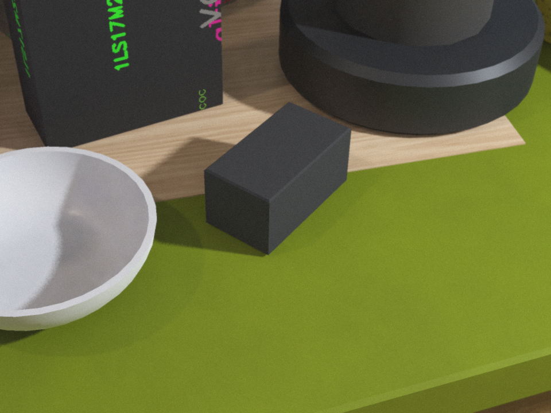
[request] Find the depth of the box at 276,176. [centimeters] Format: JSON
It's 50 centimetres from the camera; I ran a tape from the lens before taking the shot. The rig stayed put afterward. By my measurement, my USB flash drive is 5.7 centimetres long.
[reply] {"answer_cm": 50}
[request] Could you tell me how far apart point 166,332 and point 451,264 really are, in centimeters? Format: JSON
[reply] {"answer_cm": 16.4}
